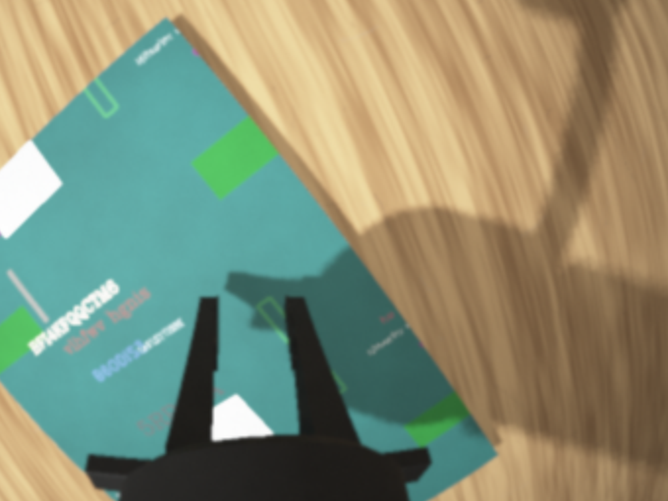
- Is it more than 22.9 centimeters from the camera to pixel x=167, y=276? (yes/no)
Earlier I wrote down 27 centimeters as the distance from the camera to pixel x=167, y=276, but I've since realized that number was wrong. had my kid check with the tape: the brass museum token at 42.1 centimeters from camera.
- no
